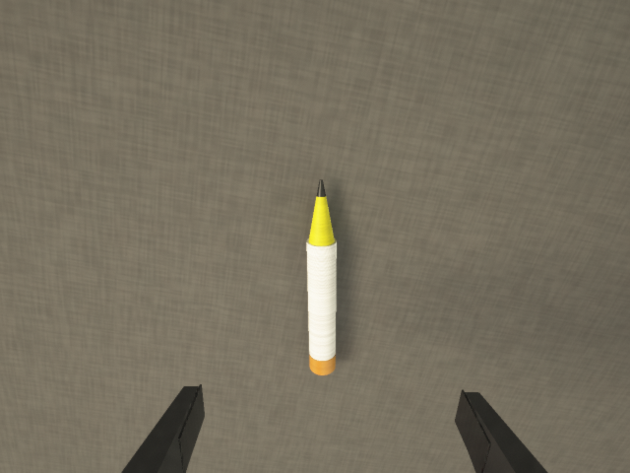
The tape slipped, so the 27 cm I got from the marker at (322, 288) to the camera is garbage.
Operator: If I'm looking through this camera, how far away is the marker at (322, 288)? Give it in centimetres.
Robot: ~21.6 cm.
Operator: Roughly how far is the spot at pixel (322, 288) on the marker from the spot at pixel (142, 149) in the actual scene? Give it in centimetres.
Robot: ~13.1 cm.
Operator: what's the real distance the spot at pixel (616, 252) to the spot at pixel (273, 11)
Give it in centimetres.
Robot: ~24.9 cm.
